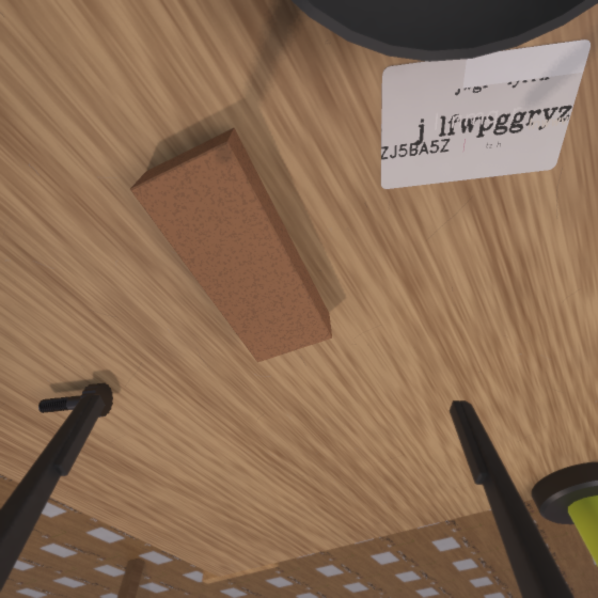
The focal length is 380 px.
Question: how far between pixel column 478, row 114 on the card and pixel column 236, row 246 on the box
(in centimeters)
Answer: Roughly 12.7 cm

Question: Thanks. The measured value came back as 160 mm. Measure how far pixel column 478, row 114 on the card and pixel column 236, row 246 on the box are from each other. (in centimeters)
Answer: 16 cm

